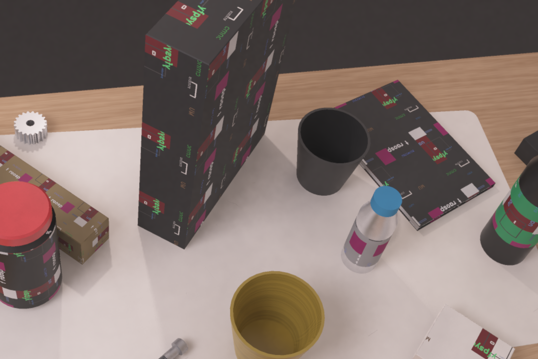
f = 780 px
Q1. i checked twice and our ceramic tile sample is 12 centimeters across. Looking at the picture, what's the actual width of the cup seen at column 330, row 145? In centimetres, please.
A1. 8.1

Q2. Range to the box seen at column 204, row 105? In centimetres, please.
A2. 65.7

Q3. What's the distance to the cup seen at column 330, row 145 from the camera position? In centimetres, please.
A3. 93.9

